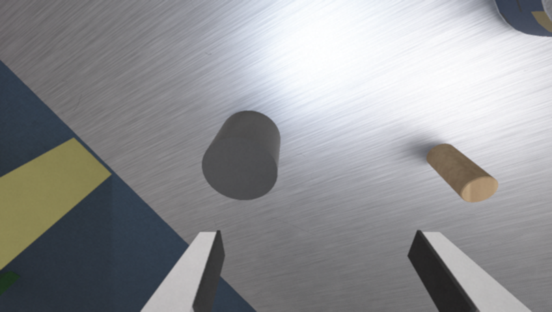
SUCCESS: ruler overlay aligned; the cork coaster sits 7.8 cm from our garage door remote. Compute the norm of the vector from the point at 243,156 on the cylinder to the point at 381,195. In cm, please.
13.1 cm

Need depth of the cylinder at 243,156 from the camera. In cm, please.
13.1 cm

